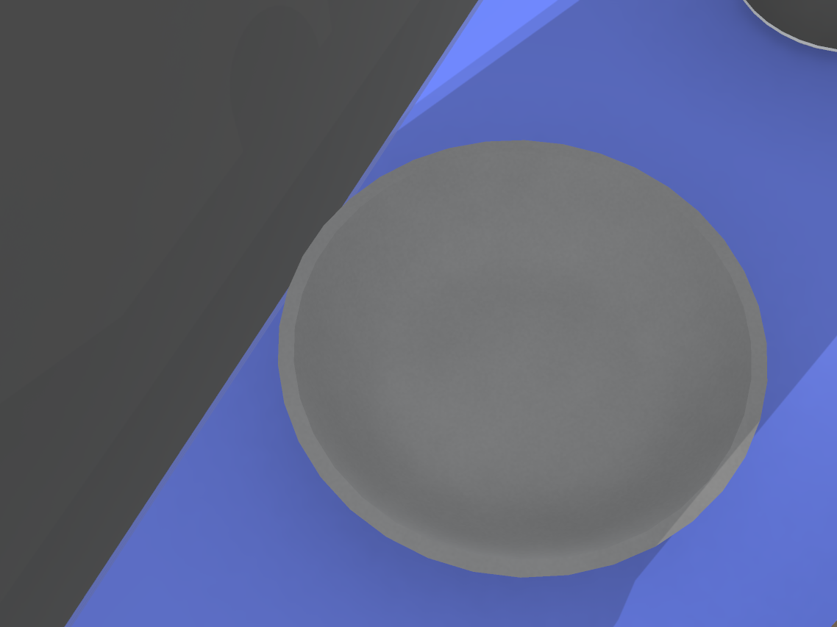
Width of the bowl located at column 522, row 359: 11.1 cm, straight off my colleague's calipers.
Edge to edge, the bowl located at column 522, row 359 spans 11.1 cm.
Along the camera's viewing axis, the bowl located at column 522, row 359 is 26.4 cm out.
